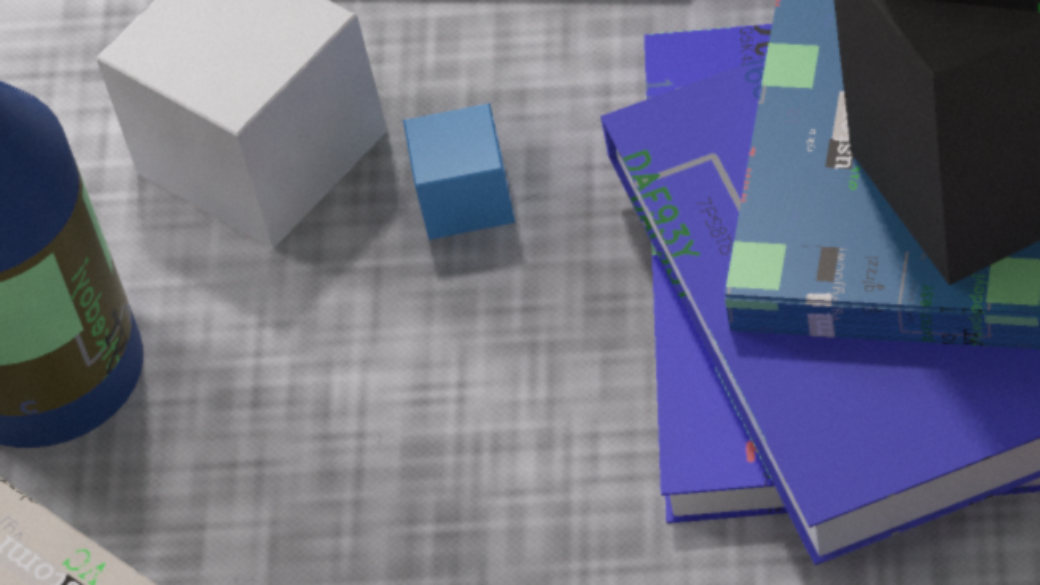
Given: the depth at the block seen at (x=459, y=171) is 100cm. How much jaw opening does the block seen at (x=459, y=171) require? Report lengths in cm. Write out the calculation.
Depth ≈ 100.0 cm (from the question)
Edge pixels: (415, 180), (502, 162)
Apparent size = √((502 − 415)² + (180 − 162)²) = 89 px
Focal length ≈ 3880 px
Real size = depth × apparent size ÷ focal length = 100.0 × 89 ÷ 3880 = 2.3 cm
